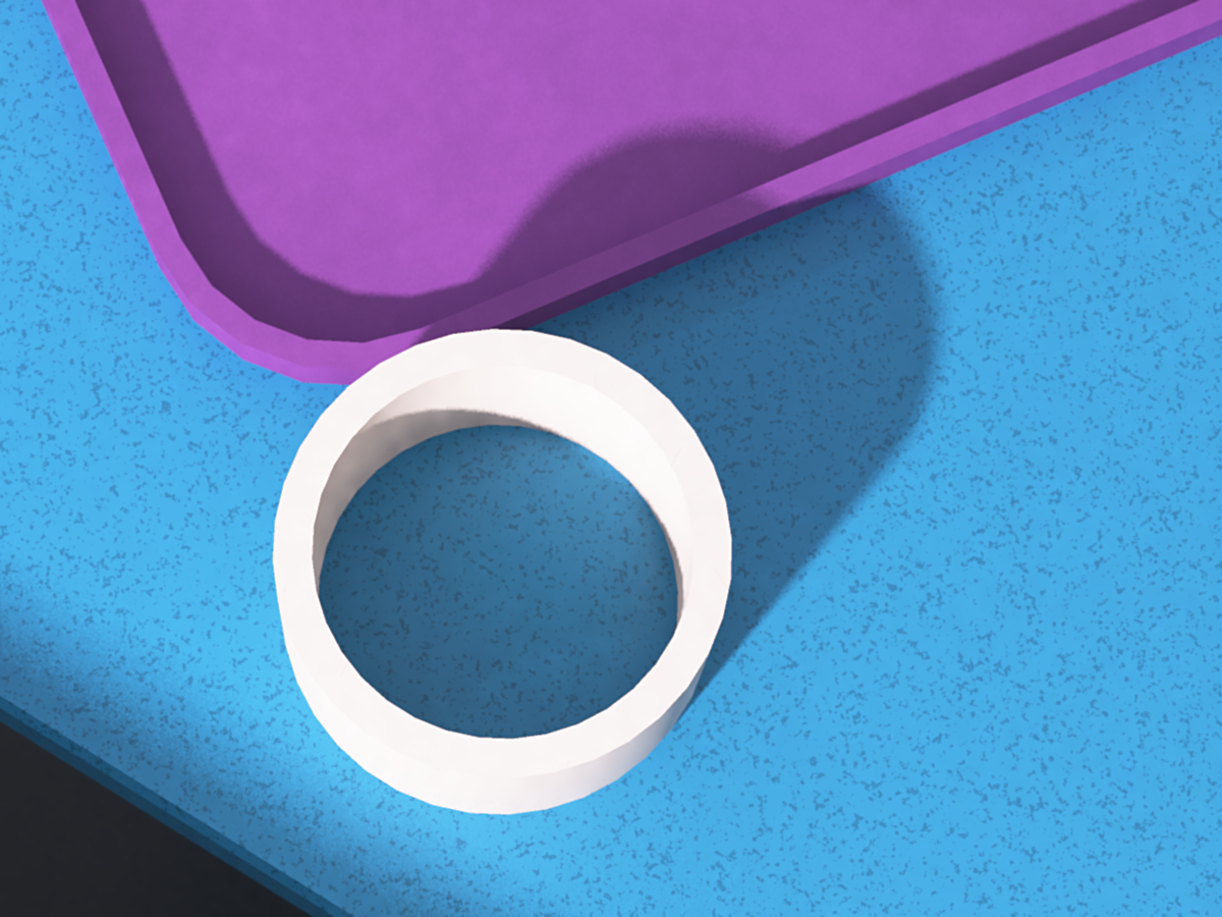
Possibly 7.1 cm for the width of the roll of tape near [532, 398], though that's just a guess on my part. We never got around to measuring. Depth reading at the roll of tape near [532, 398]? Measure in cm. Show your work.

True size ≈ 9.1 cm
Edges: (278, 601), (730, 541)
Size in pixels = √((730 - 278)² + (601 - 541)²) = 456 px
Focal length ≈ 3910 px
Depth = focal length × true size / size in pixels = 3910 × 9.1 / 456 = 78.0 cm
